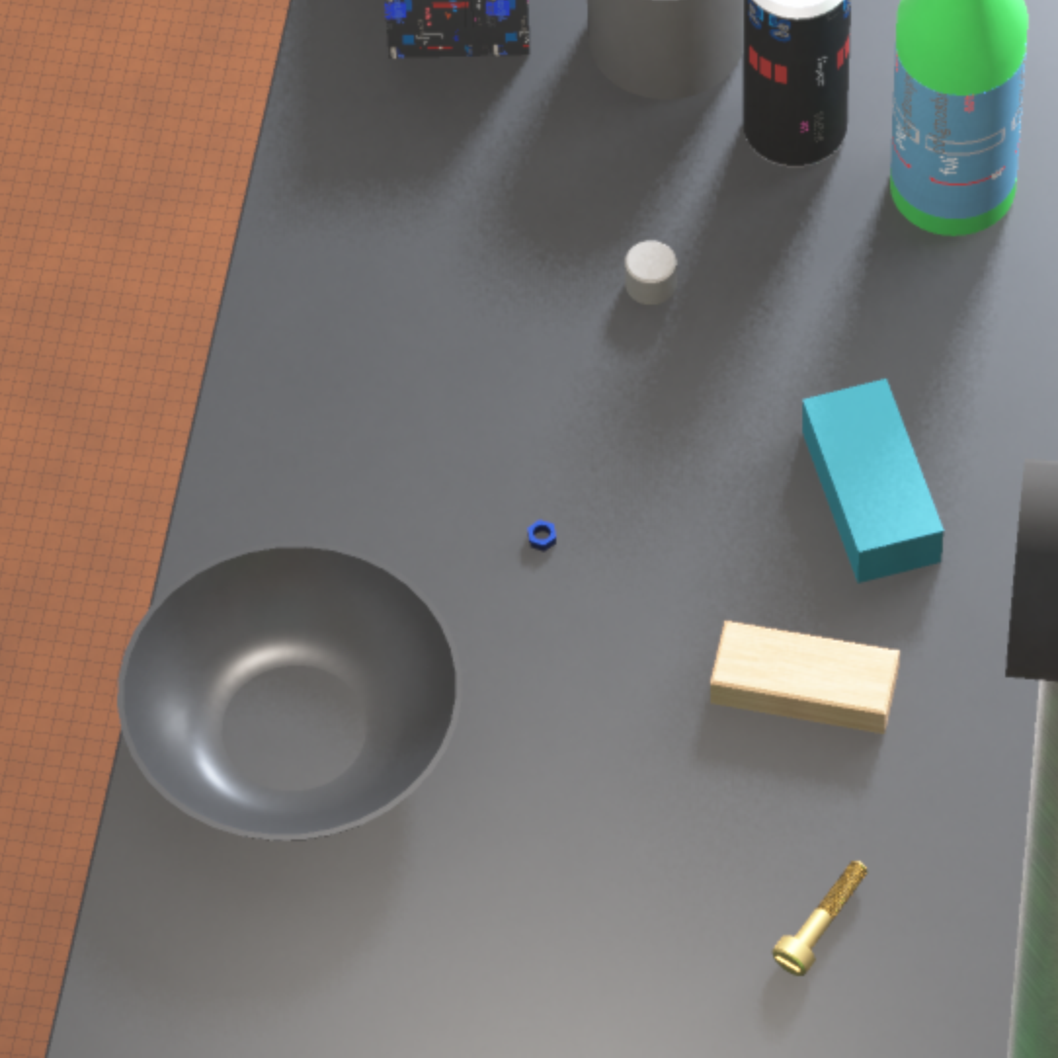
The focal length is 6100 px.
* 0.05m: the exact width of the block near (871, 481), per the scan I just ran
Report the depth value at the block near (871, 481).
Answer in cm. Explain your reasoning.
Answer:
Physical size ~ 5.0 cm (given)
Endpoints: (826, 497), (917, 464)
Apparent size = sqrt((917 - 826)**2 + (497 - 464)**2) = 97 px
Distance from the camera = focal length * physical size / apparent size = 6100 * 5.0 / 97 = 314.4 cm
